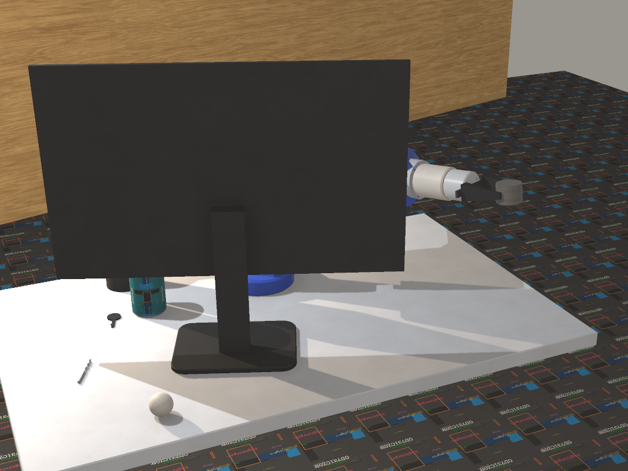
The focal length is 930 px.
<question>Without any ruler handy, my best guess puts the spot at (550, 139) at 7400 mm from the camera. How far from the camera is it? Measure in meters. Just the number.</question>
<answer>5.88</answer>
